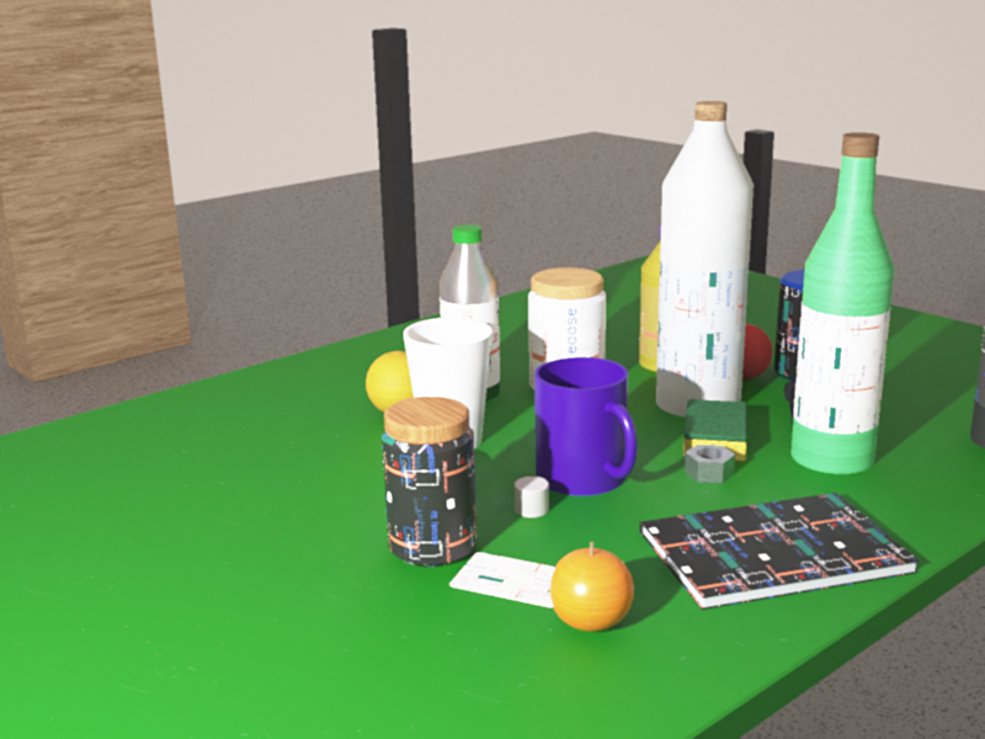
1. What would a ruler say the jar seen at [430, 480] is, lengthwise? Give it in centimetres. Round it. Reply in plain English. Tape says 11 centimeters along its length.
Along its longest axis, the jar seen at [430, 480] measures 11 centimeters.
